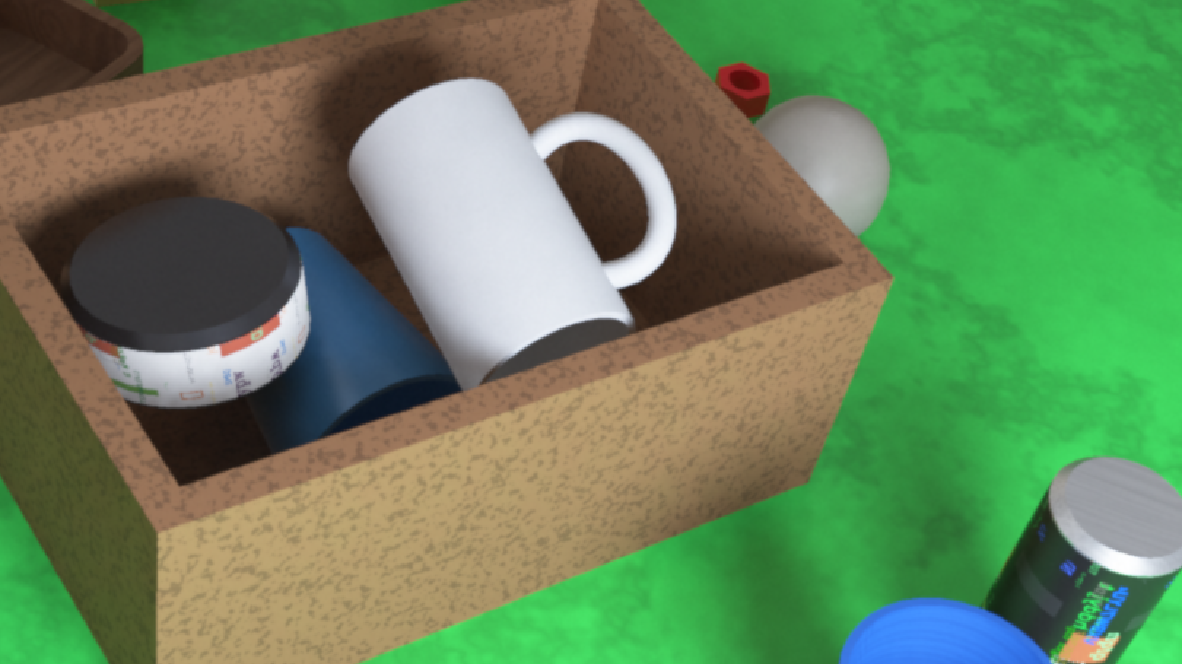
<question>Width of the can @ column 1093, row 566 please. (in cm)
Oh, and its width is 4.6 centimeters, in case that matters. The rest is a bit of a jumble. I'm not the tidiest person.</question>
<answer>4.6 centimeters</answer>
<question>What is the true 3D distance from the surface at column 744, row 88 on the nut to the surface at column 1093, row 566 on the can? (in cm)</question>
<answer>37.4 centimeters</answer>
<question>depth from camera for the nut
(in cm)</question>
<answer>85.7 centimeters</answer>
